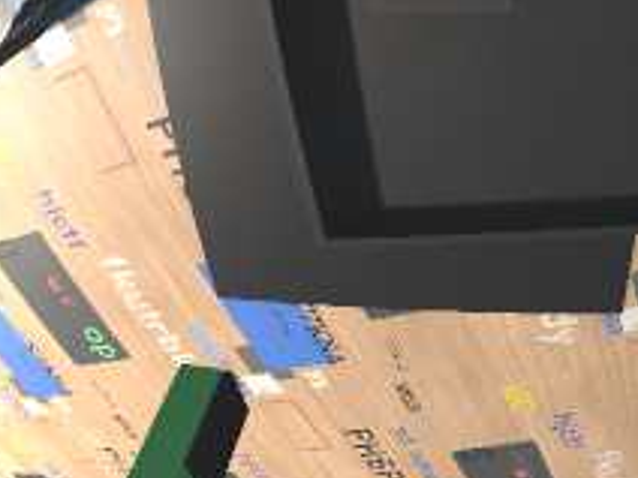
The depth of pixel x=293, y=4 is 295 mm.
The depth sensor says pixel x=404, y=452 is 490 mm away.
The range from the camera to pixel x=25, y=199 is 422 mm.
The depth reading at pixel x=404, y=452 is 490 mm.
